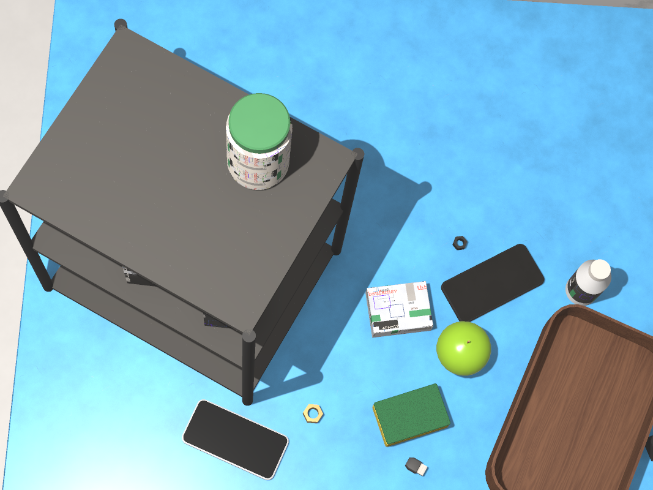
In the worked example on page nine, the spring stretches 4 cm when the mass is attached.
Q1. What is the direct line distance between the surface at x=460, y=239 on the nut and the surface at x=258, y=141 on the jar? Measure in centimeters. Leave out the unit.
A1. 63

